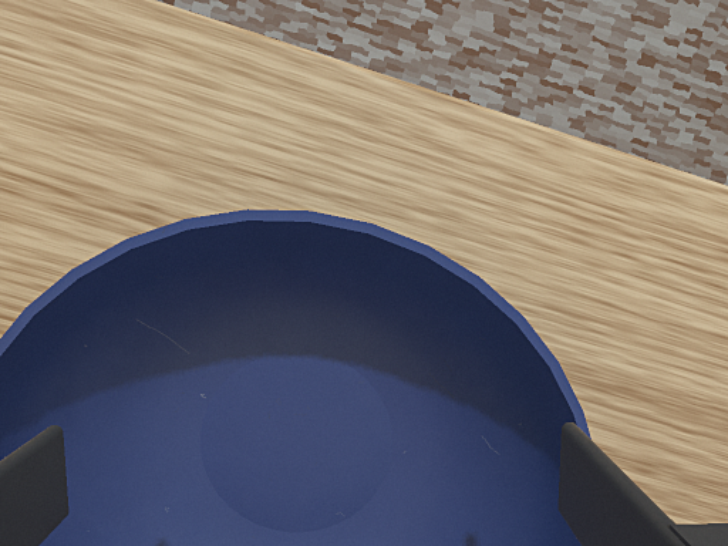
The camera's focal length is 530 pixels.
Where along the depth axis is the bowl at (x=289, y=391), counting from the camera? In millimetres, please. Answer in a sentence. I'd say 217 millimetres.
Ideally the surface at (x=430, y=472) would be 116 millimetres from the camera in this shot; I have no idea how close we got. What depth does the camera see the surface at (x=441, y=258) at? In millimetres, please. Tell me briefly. 149 millimetres from the camera.
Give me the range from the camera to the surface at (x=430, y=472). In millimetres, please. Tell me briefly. Depth: 220 millimetres.
